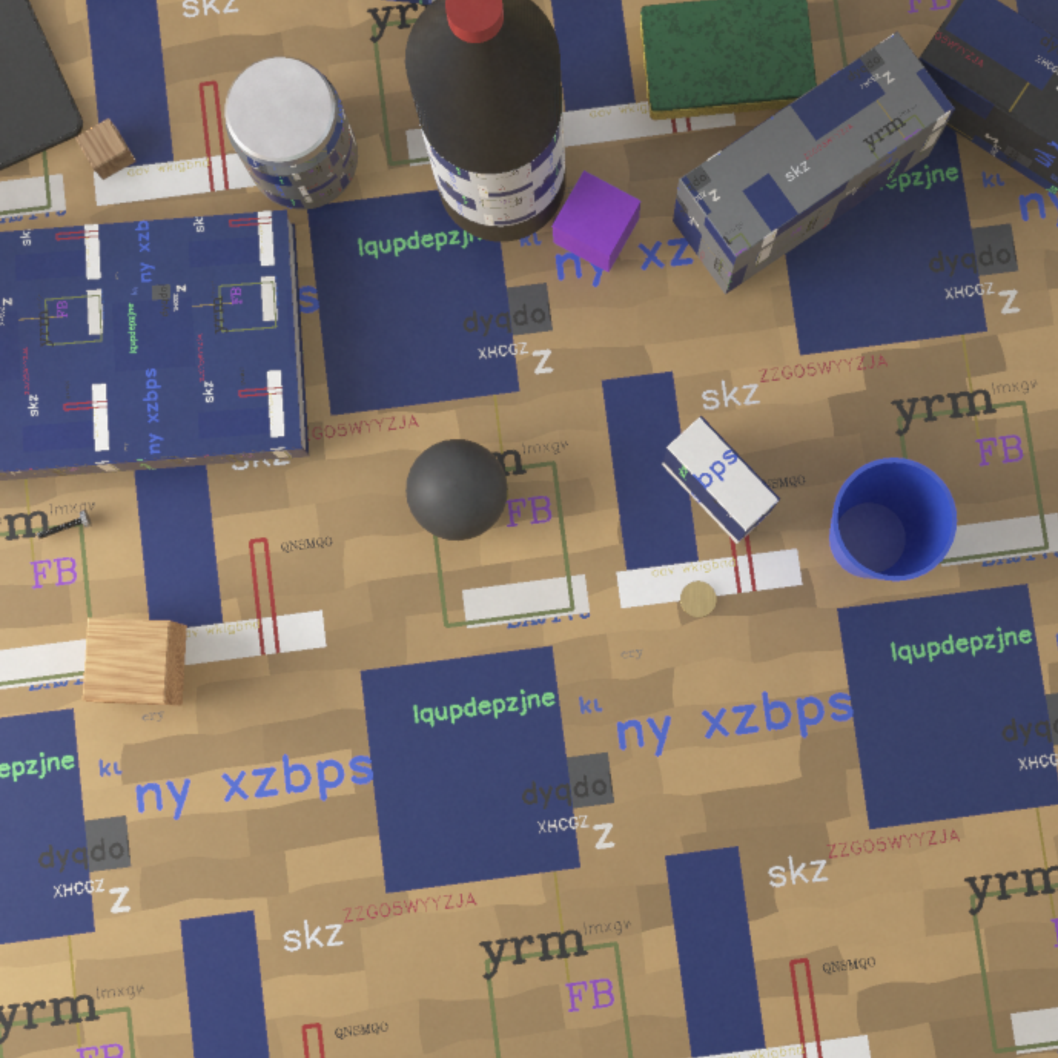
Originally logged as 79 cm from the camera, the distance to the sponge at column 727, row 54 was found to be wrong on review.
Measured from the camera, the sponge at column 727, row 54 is 130 cm away.
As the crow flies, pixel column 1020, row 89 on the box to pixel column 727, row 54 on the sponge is 20 cm.
